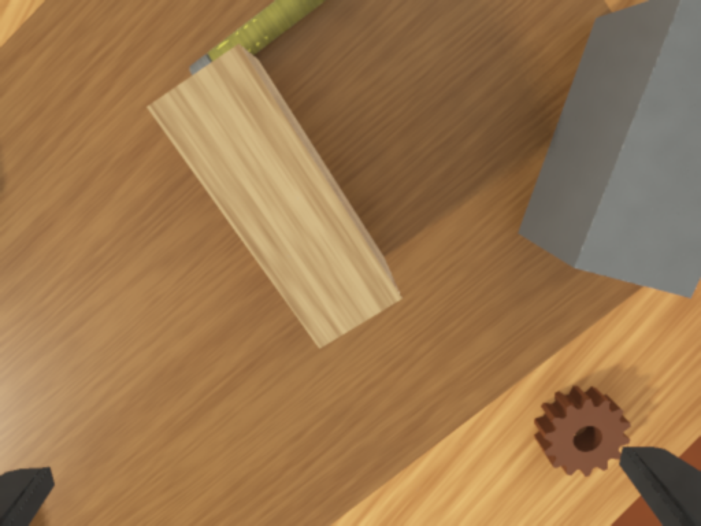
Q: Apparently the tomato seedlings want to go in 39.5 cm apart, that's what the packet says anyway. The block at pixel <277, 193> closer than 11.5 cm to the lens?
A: no
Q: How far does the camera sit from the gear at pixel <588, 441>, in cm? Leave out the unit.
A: 26.9
